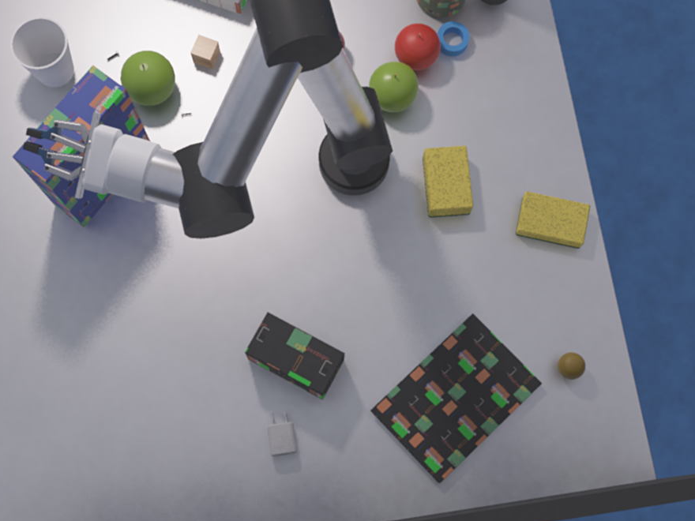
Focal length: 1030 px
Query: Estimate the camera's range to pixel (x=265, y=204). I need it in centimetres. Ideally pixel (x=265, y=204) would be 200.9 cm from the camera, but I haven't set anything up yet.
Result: 156.6
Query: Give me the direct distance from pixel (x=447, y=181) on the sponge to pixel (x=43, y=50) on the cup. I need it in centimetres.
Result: 66.4
